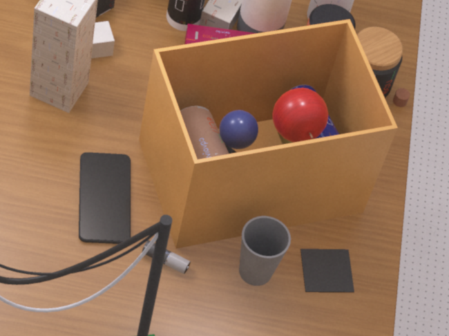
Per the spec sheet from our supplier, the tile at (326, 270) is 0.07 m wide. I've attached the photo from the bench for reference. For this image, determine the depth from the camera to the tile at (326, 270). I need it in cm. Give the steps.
True size ≈ 7.0 cm (your figure)
Edges: (302, 270), (351, 271)
Size in pixels = sqrt((351 - 302)^2 + (271 - 270)^2) = 49 px
Focal length ≈ 1510 px
Distance from the camera = focal length * true size / size in pixels = 1510 * 7.0 / 49 = 215.7 cm
